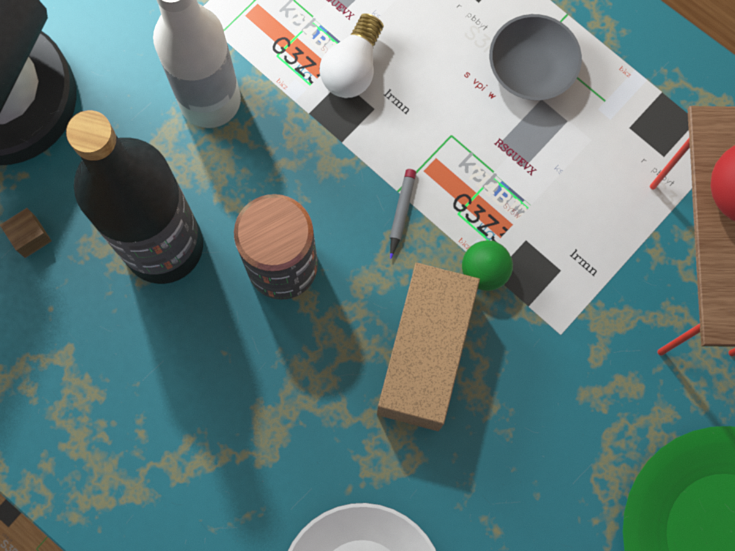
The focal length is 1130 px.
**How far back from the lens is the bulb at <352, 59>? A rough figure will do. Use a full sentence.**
The depth of the bulb at <352, 59> is 105 cm.

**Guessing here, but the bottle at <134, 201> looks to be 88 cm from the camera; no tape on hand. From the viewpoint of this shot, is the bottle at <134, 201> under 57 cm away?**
no

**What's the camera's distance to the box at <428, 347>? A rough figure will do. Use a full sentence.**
The camera sees the box at <428, 347> at a depth of 97 cm.

